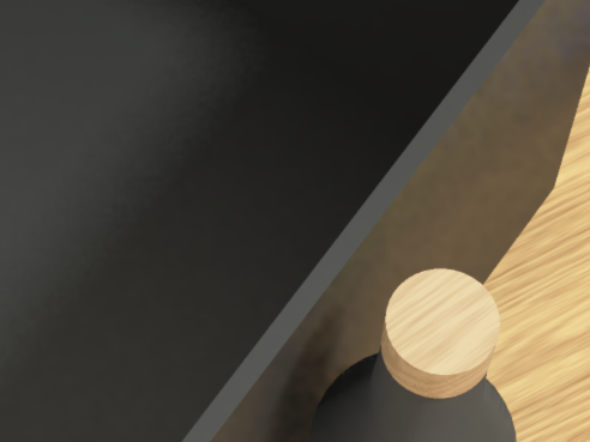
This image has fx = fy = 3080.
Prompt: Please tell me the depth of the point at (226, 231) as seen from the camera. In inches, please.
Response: 41.7

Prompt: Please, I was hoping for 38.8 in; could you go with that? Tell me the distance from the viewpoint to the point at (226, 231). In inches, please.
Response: 41.7

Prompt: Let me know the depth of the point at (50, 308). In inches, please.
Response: 41.1

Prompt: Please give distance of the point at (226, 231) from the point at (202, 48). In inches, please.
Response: 2.8

